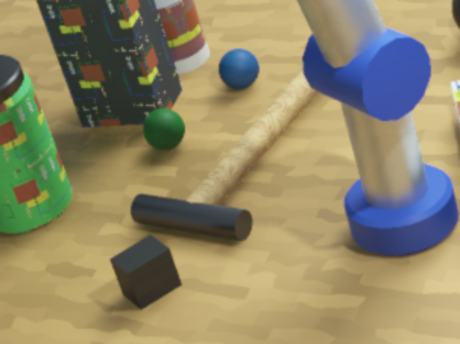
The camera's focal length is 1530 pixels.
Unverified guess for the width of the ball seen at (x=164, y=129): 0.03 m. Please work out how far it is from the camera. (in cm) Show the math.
Physical size ~ 3.8 cm
Opposite edges: (143, 129), (184, 129)
Size in the image = 184 - 143 = 41 px
Distance from the camera = focal length * physical size / size in the image = 1530 * 3.8 / 41 = 141.8 cm
